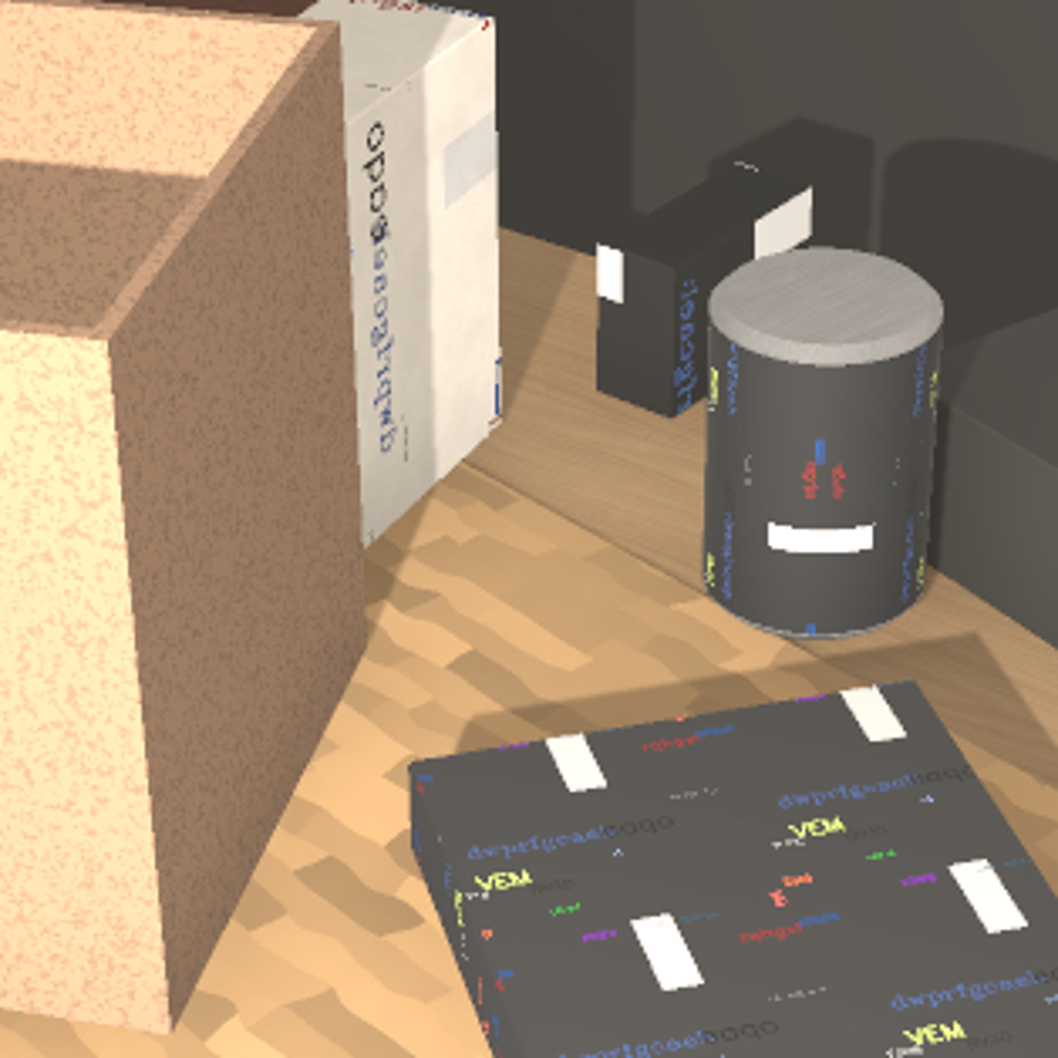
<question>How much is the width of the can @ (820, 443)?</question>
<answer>approximately 72 millimeters</answer>
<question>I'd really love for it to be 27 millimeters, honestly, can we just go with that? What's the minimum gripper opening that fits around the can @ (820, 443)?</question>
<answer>approximately 72 millimeters</answer>
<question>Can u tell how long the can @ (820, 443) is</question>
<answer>approximately 125 millimeters</answer>
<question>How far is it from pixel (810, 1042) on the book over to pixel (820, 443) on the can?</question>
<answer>approximately 237 millimeters</answer>
